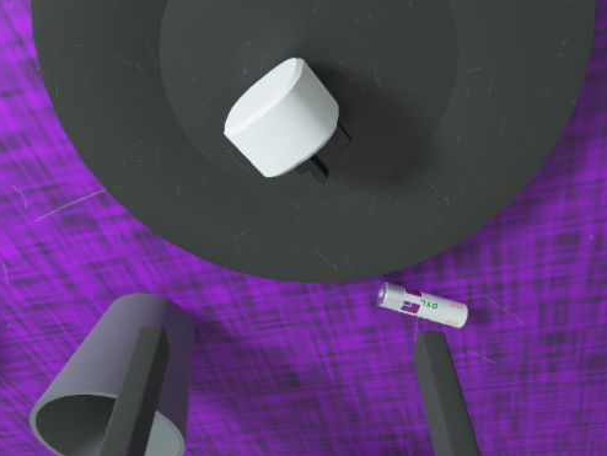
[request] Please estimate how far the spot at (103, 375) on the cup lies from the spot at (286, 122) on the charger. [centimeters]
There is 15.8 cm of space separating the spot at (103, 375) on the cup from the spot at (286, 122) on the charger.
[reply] 15.8 cm
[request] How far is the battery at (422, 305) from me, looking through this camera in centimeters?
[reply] ~28.4 cm
